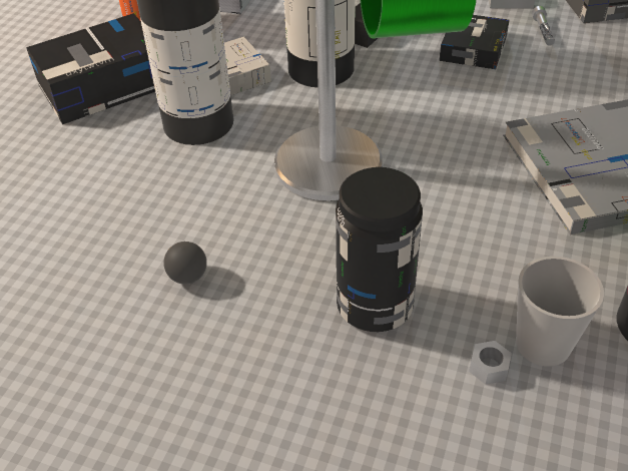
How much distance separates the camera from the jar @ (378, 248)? ~25.4 in.
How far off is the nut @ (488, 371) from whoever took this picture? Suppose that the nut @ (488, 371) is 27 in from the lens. 27 in.
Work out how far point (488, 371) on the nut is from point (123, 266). ~15 in.
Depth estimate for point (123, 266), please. ~31.8 in.
